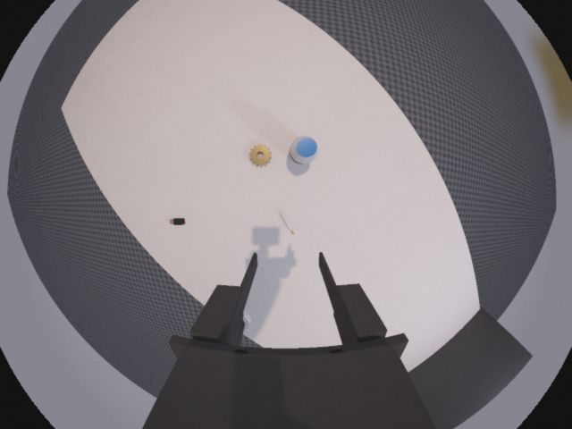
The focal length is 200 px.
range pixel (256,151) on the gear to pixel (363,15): 1.53 metres
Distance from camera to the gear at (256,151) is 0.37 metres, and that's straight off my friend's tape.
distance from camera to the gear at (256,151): 0.37 metres
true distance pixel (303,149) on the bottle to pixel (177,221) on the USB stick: 0.33 metres
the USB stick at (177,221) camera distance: 0.41 metres
